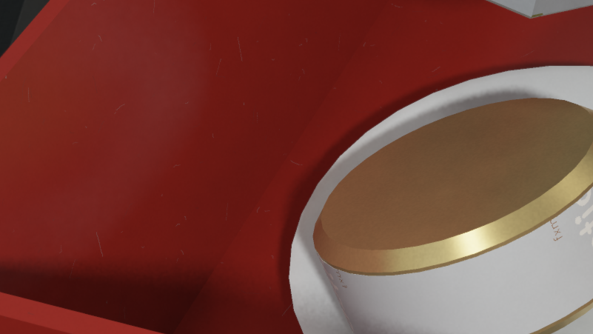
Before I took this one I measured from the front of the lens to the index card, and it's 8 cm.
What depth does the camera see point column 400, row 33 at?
About 54 cm from the camera.
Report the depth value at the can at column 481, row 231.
That's 37.5 cm.
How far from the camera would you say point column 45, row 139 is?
Somewhere near 39 cm.
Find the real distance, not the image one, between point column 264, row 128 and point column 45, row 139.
My estimate is 11.2 cm.
